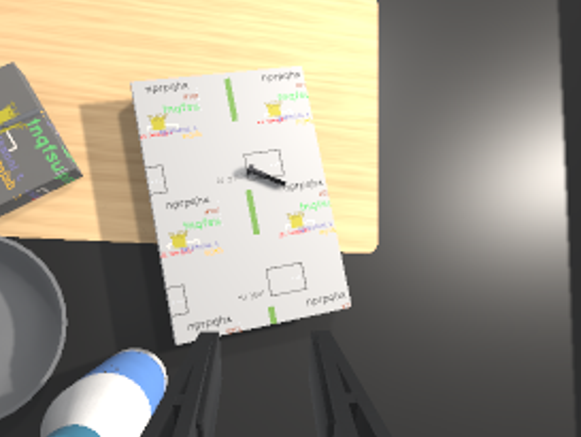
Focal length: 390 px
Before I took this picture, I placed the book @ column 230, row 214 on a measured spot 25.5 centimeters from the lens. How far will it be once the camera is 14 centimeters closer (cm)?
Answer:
11.5 centimeters
